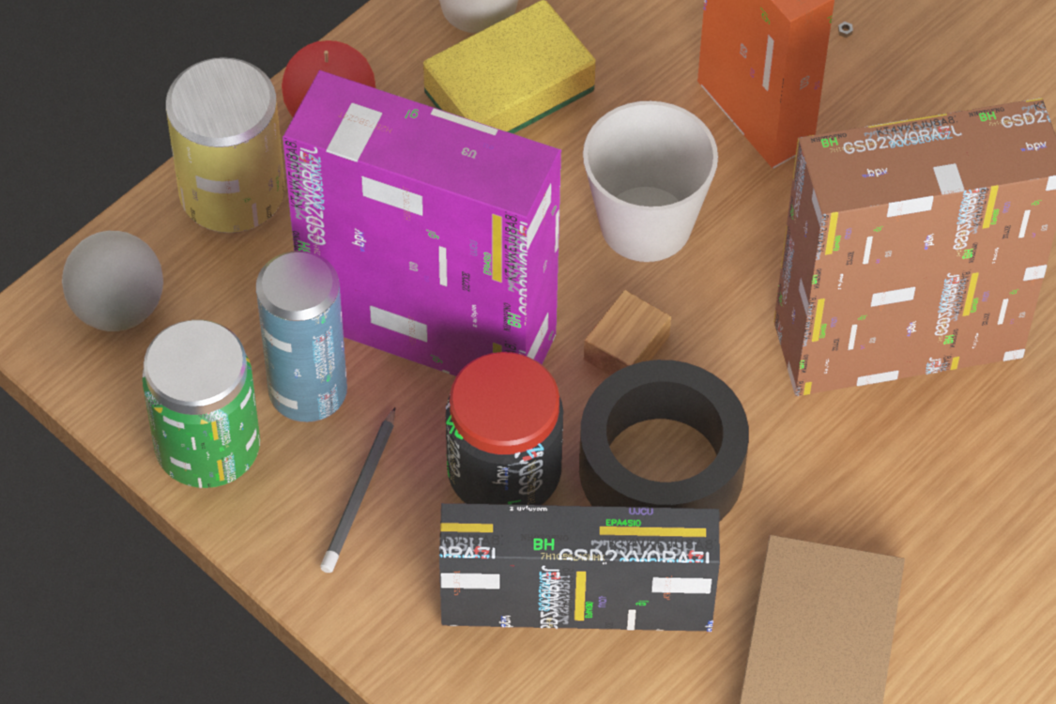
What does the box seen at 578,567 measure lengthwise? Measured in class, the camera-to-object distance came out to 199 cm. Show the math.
Depth = 199.0 cm, as given
Opposite edges: (440, 564), (718, 570)
Size in the image = sqrt((718 - 440)^2 + (570 - 564)^2) = 278 px
Focal length ≈ 3210 px
Real size = depth * size in the image / focal length = 199.0 * 278 / 3210 = 17.2 cm
